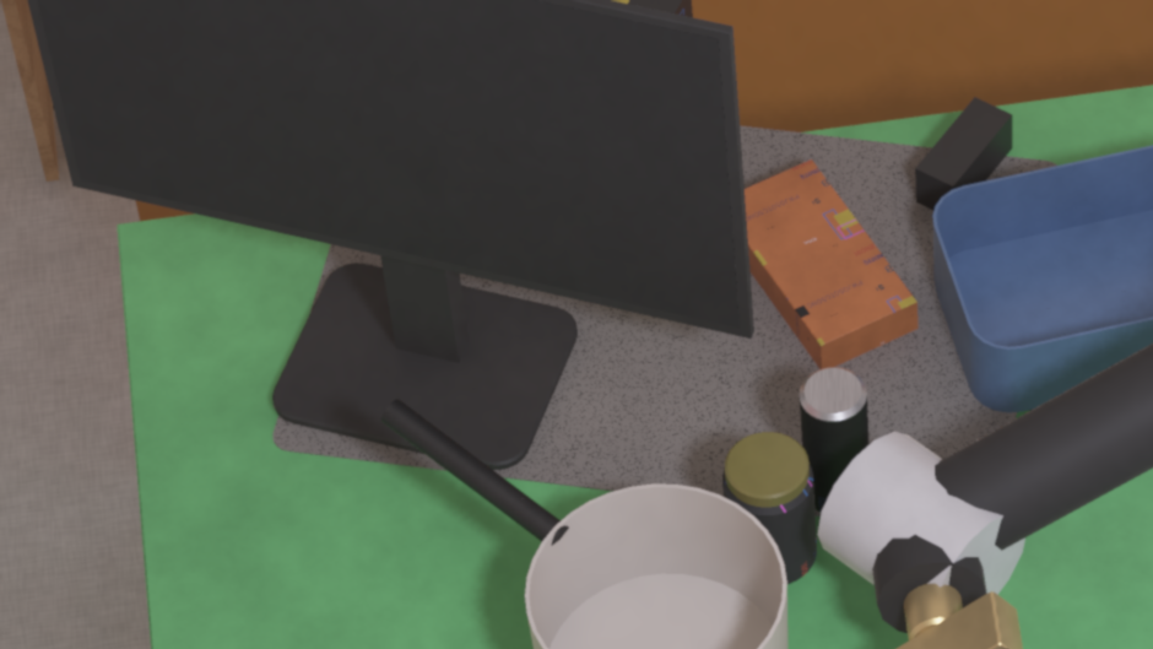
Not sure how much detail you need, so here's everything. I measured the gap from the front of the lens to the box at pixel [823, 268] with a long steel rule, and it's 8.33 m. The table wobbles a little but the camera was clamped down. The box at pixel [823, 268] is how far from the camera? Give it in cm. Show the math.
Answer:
Depth ≈ 833.0 cm (given)
Answer: 833.0 cm
